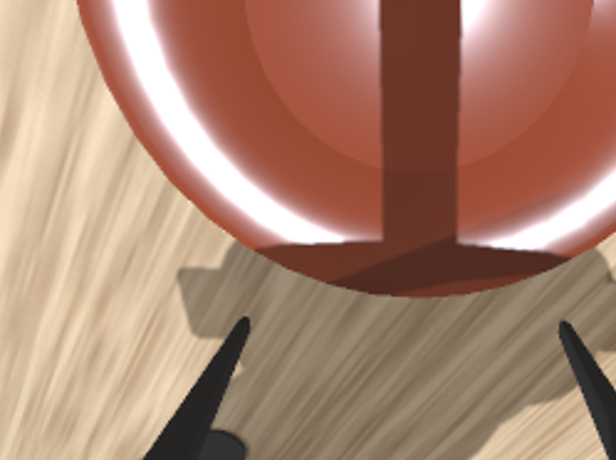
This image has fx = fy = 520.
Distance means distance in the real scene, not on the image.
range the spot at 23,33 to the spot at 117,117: 1.1 inches.
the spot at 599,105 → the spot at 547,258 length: 1.6 inches.
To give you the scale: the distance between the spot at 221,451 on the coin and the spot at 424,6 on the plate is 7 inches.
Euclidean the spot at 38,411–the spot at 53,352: 1.4 inches.
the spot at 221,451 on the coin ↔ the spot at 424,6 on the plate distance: 7 inches.
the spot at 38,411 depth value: 8.7 inches.
